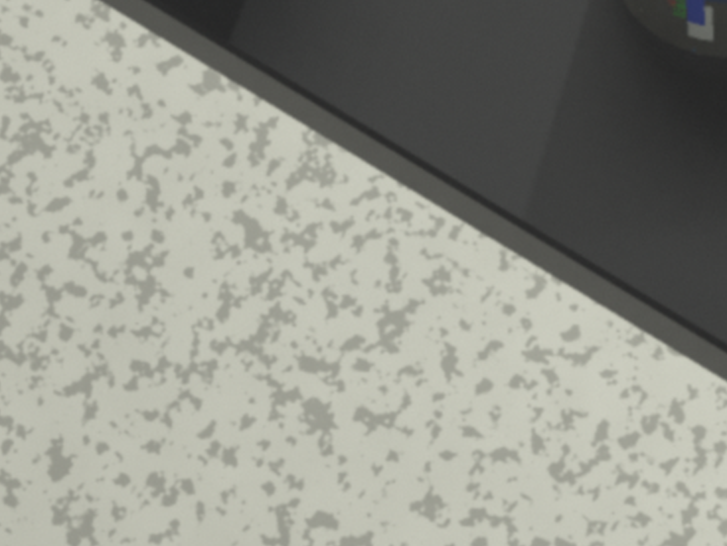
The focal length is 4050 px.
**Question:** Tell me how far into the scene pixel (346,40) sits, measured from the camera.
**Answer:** Around 122.9cm.

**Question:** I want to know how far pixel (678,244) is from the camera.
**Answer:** Around 119.5cm.

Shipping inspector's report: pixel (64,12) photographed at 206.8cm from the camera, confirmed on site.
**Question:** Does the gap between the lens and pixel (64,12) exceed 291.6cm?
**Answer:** No.

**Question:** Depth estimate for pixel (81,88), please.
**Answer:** Around 205.2cm.

